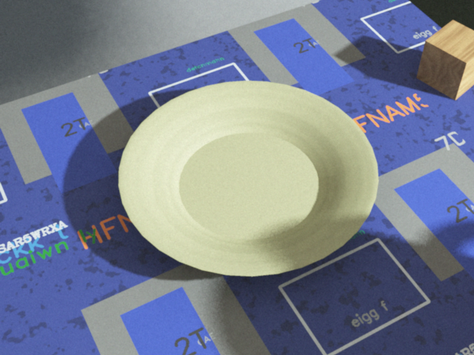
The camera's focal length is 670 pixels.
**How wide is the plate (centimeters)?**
14

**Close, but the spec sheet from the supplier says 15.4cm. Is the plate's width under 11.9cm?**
no

